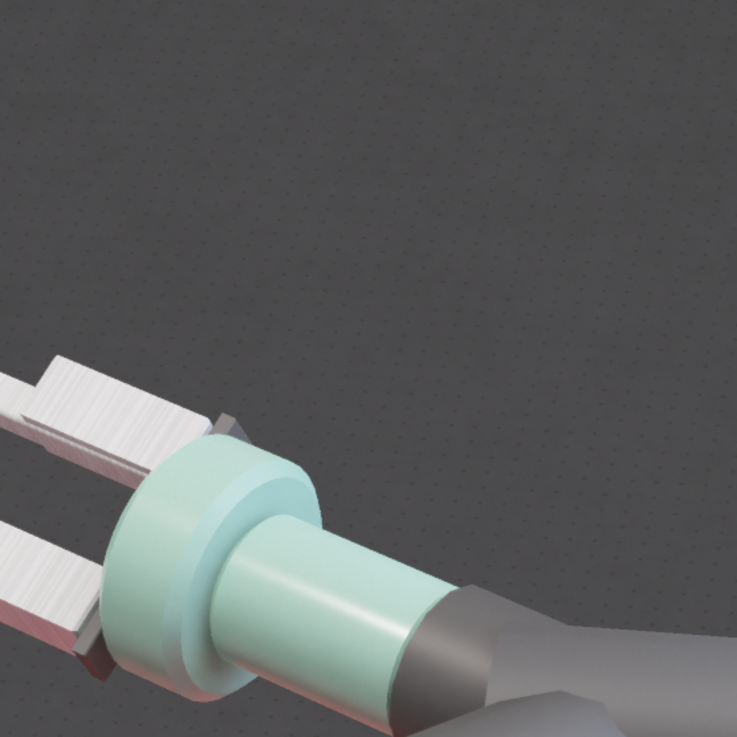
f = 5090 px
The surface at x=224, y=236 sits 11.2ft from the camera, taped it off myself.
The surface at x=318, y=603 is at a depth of 4.6ft.
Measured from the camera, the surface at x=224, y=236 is 11.2ft away.
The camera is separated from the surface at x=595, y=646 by 4.5ft.
